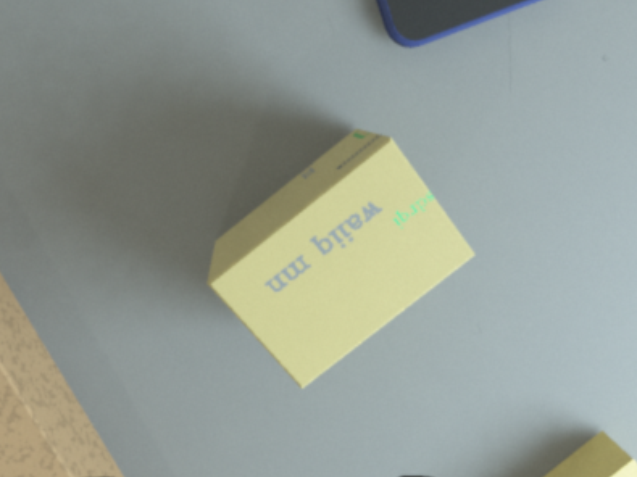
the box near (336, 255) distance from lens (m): 0.195
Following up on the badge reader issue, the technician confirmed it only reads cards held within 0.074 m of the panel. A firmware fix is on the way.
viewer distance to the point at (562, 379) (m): 0.283
